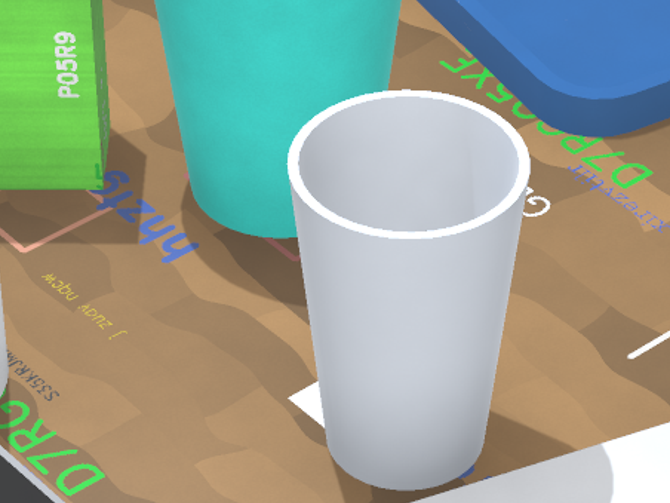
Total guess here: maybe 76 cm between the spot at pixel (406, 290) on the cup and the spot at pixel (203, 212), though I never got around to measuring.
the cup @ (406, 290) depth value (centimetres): 83.8
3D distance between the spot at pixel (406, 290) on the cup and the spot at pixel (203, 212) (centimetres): 17.3
